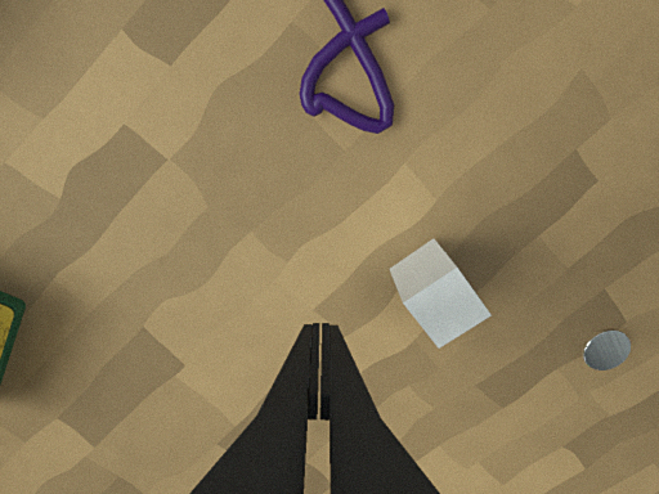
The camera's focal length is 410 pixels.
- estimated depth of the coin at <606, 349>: 17.7 cm
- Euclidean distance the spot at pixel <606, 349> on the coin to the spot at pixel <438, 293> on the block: 9.7 cm
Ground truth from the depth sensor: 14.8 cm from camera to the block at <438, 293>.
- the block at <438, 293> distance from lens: 14.8 cm
